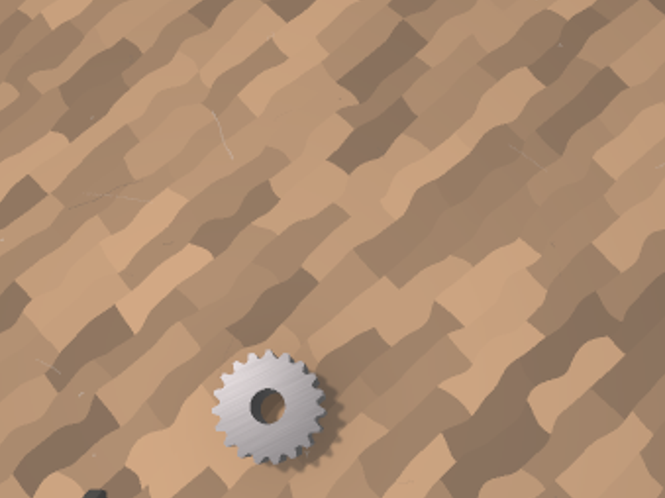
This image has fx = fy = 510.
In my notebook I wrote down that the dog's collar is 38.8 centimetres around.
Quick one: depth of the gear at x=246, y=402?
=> 17.9 centimetres
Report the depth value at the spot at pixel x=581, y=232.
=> 22.4 centimetres
